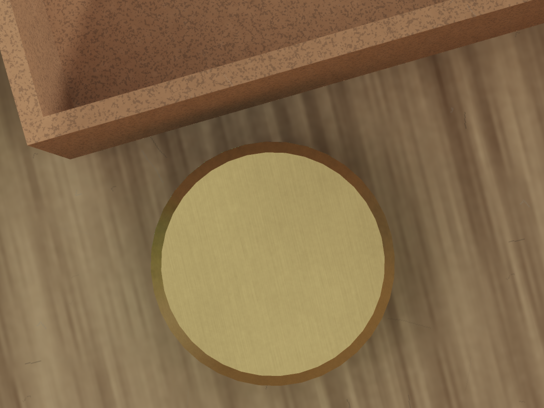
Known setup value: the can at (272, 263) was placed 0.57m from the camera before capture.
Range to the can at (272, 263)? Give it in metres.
0.57m
